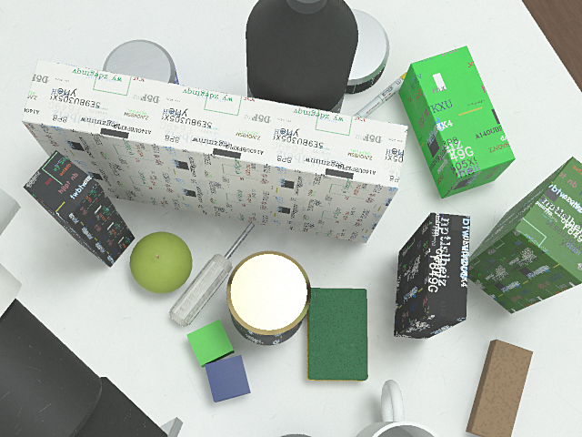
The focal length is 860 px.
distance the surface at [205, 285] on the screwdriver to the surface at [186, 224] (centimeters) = 7.3
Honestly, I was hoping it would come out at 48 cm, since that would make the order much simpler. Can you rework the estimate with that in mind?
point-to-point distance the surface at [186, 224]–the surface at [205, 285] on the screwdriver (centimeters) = 7.3
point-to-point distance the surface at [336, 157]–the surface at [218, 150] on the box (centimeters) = 9.2
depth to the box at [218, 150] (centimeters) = 66.8
